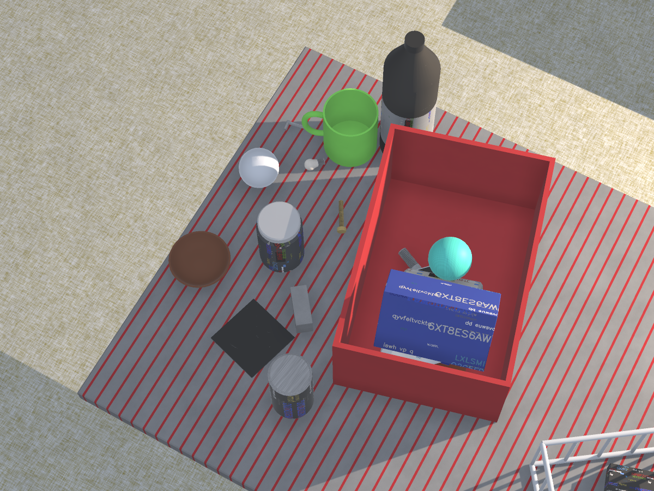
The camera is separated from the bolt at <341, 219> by 212 centimeters.
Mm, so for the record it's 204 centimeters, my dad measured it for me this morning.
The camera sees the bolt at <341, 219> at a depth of 204 centimeters.
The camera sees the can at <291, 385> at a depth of 181 centimeters.
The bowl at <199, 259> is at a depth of 202 centimeters.
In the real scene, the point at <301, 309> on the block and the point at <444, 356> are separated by 25 centimeters, point to point.
